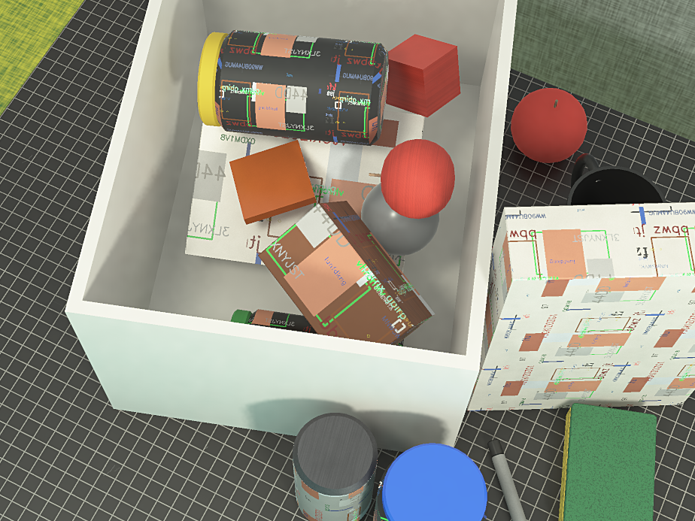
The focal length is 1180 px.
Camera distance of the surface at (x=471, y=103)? 1190 millimetres
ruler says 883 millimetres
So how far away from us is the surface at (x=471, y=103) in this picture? 883 millimetres
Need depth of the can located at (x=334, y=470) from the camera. 670 millimetres
